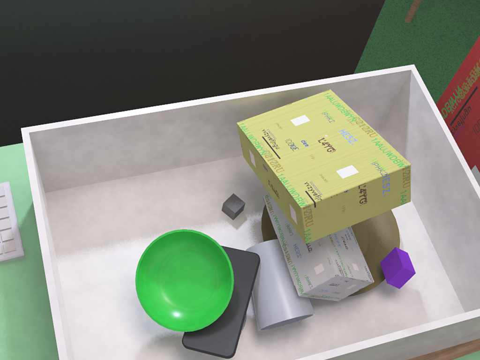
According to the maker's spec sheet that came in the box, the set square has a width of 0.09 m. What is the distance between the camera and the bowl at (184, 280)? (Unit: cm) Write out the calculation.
True size ≈ 13.3 cm
Edge pixels: (149, 315), (219, 245)
Apparent size = √((219 - 149)² + (315 - 245)²) = 99 px
Focal length ≈ 650 px
Distance = focal length · true size / apparent size = 650 · 13.3 / 99 = 87.3 cm
